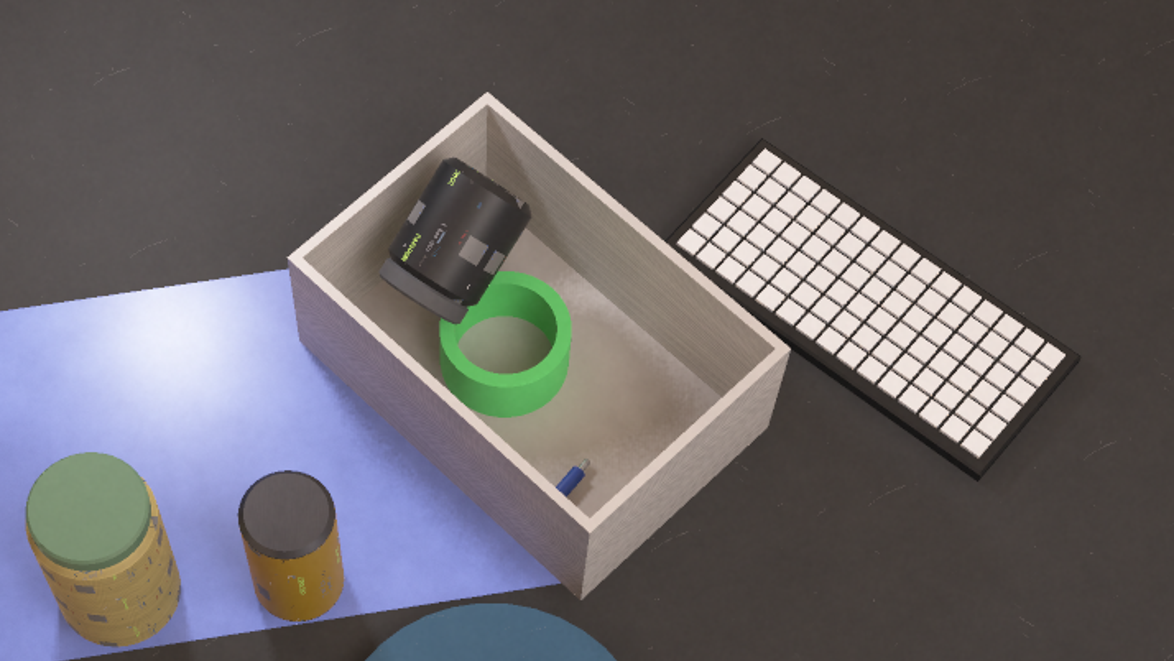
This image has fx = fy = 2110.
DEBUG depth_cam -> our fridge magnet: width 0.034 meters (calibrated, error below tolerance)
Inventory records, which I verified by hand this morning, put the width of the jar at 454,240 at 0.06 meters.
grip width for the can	0.05 meters
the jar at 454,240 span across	0.06 meters
